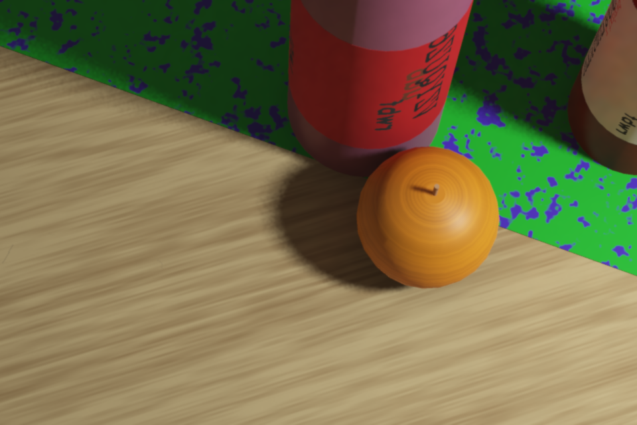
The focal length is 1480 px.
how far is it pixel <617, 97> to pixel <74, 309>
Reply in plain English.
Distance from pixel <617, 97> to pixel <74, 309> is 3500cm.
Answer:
That 3500cm doesn't fit this picture. I'd estimate 30.9cm.
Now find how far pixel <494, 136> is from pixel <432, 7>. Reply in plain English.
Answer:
That's roughly 20cm.
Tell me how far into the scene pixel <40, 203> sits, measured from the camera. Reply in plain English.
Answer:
It's about 81.6cm away.
